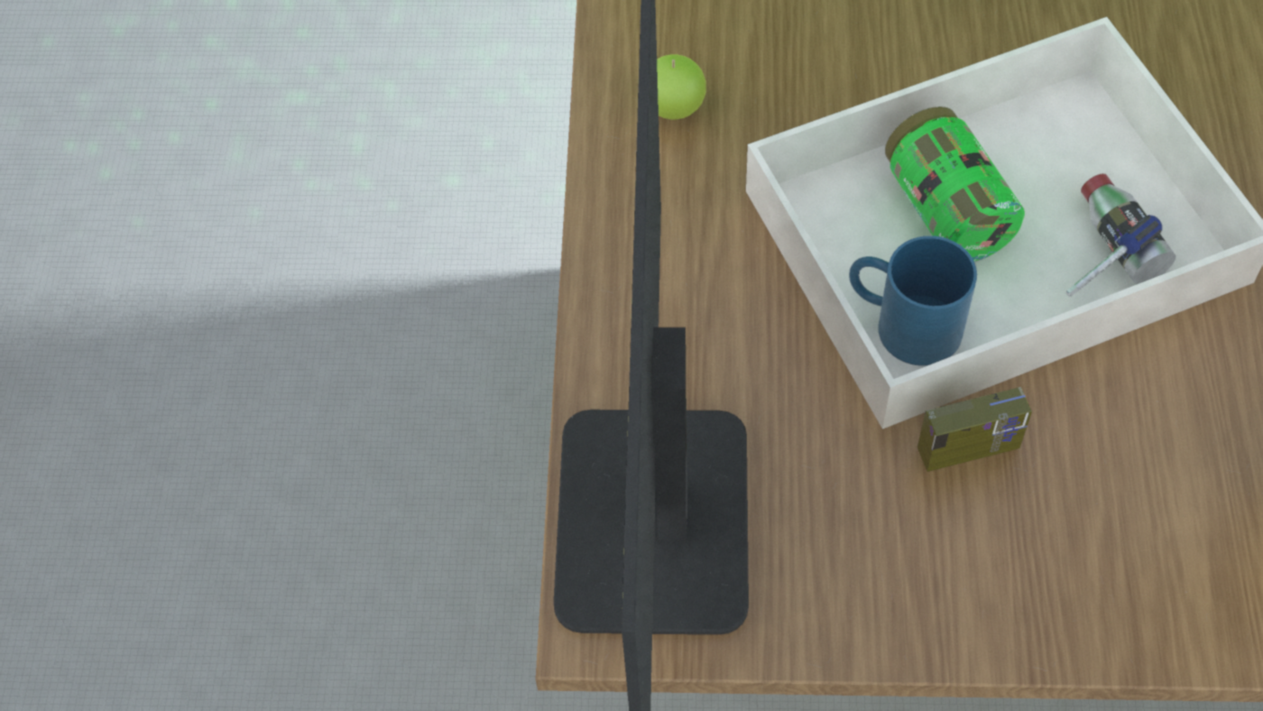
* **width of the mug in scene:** 0.09 metres
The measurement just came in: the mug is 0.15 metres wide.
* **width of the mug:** 0.15 metres
